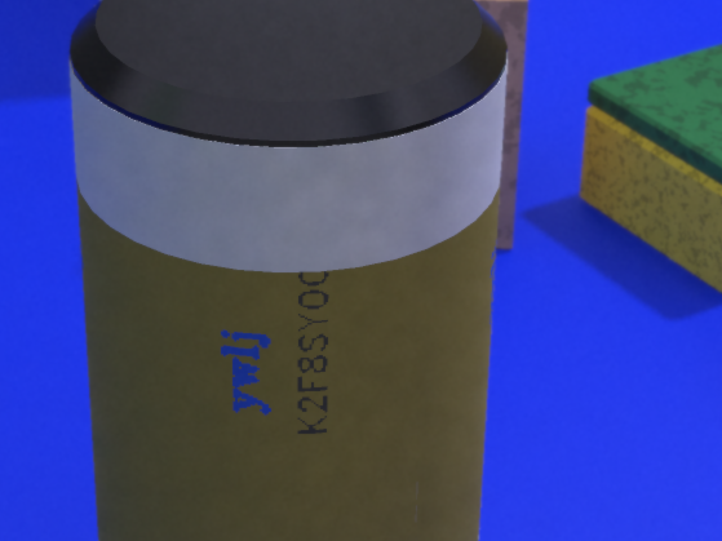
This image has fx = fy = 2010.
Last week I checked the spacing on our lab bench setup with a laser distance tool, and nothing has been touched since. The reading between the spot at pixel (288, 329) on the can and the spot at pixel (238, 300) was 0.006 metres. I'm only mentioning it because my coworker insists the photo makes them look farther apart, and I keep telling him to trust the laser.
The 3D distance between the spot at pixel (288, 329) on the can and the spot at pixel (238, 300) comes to 0.006 metres.
